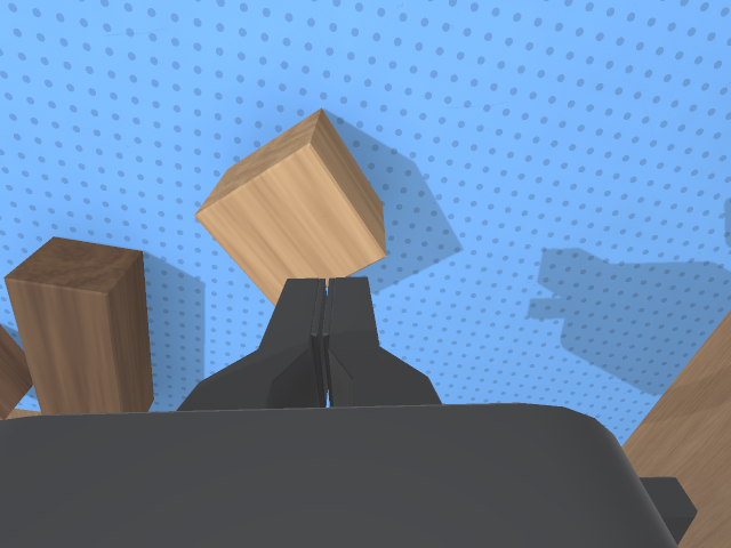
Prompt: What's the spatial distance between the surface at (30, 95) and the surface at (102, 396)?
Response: The straight-line distance between the surface at (30, 95) and the surface at (102, 396) is 163 millimeters.

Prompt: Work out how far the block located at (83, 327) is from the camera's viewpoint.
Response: The z-distance from the camera to the block located at (83, 327) is 235 millimeters.

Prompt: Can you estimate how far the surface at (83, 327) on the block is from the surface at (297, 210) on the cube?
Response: The 3D distance between the surface at (297, 210) on the cube and the surface at (83, 327) on the block comes to 139 millimeters.

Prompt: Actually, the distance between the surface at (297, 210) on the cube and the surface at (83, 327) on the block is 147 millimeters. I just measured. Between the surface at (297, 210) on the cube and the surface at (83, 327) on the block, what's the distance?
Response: The distance from the surface at (297, 210) on the cube to the surface at (83, 327) on the block is 147 millimeters.

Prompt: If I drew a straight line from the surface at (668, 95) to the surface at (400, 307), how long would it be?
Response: A string stretched from the surface at (668, 95) to the surface at (400, 307) would measure 186 millimeters.

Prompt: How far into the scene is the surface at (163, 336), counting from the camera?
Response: The surface at (163, 336) is at a depth of 313 millimeters.

